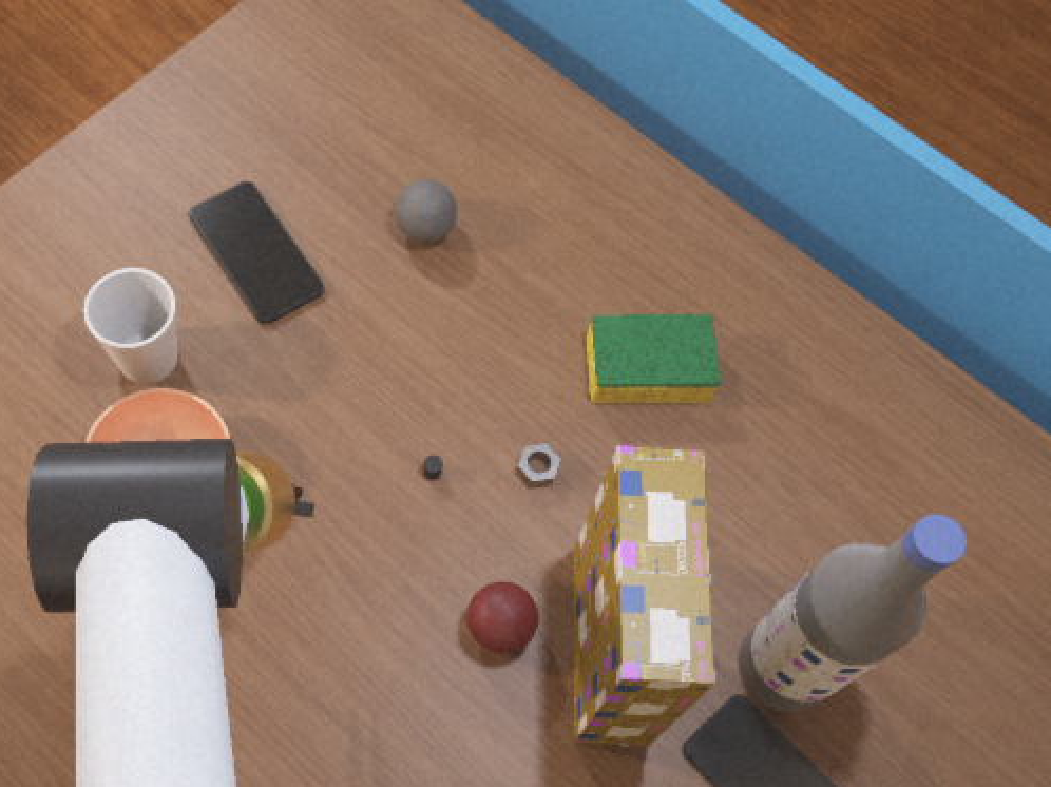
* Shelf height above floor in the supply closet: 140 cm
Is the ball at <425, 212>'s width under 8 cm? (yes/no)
yes
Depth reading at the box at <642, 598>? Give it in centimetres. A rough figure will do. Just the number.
80
